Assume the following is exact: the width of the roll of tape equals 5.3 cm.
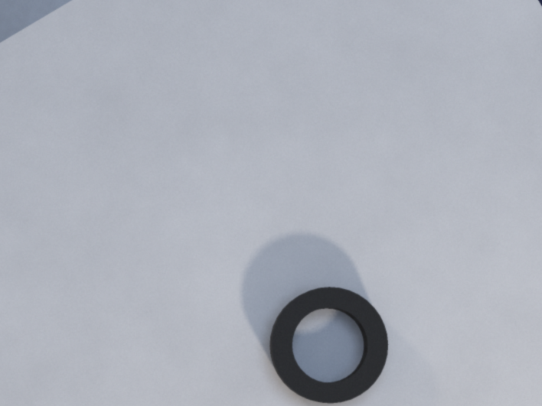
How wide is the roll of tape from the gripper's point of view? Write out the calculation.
True size ≈ 5.3 cm, as given
Answer: 5.3 cm
